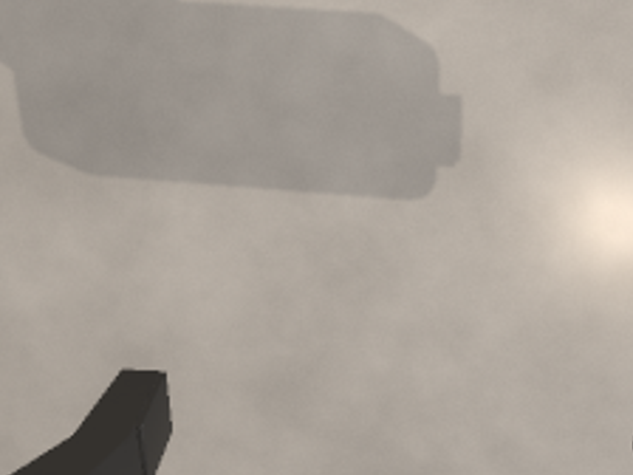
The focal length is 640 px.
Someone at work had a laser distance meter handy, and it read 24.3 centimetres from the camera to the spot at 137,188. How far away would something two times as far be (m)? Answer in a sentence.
That comes to 0.486 meters.
